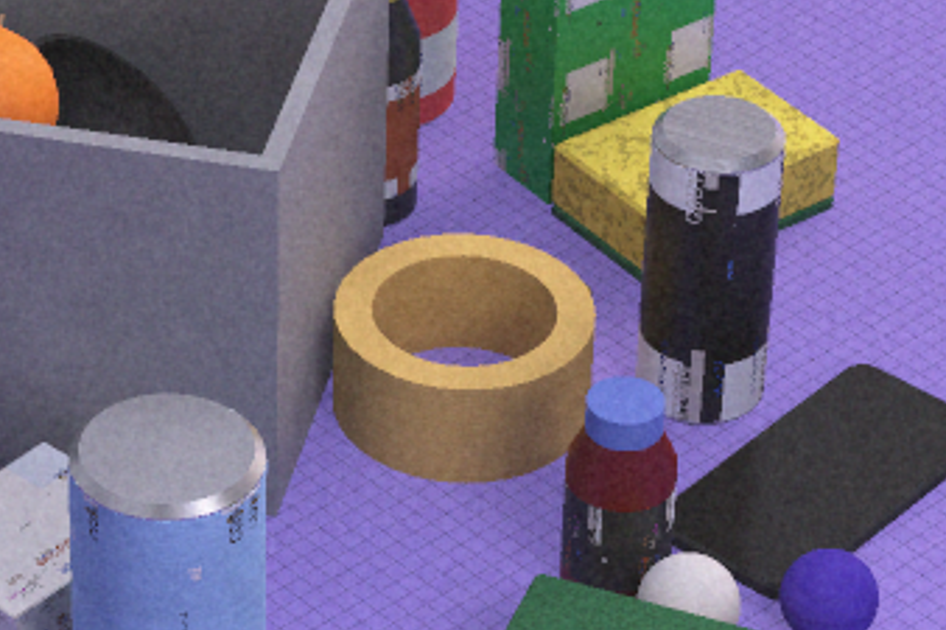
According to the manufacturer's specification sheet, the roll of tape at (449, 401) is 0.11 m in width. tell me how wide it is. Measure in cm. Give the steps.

Physical span ~ 11.0 cm (from the question)
Answer: 11.0 cm
